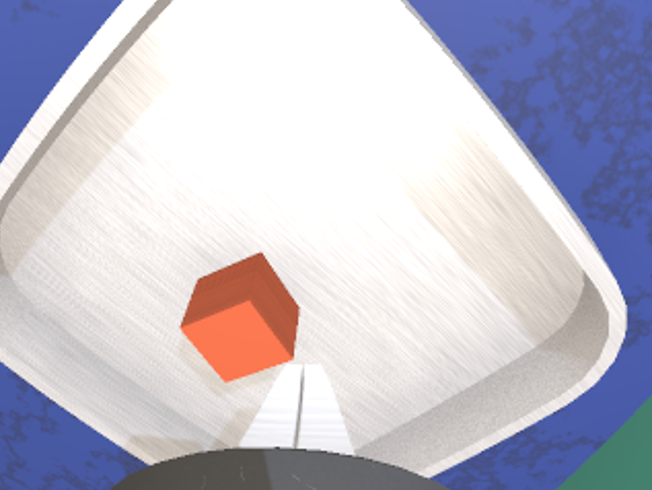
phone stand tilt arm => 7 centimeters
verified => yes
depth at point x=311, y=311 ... 23 centimeters
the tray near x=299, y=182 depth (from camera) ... 20 centimeters
